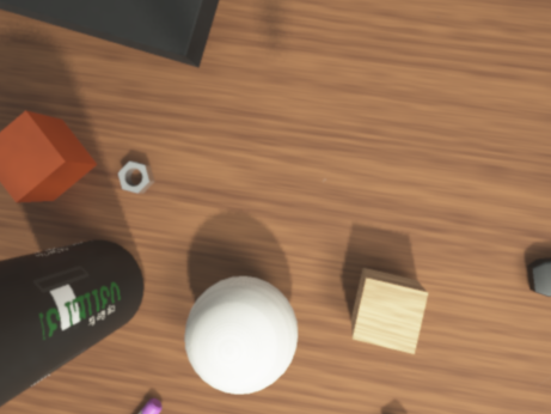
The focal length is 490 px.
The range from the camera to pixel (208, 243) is 283 millimetres.
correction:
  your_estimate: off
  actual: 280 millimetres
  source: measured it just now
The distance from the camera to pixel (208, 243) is 280 millimetres.
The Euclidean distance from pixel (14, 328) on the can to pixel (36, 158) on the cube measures 110 millimetres.
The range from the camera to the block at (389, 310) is 239 millimetres.
